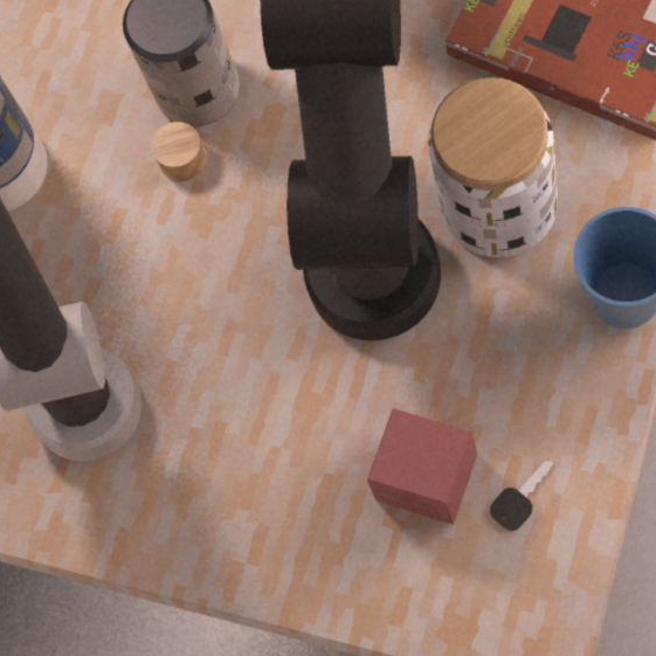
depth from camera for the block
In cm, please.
143
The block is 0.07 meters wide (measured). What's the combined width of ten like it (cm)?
70
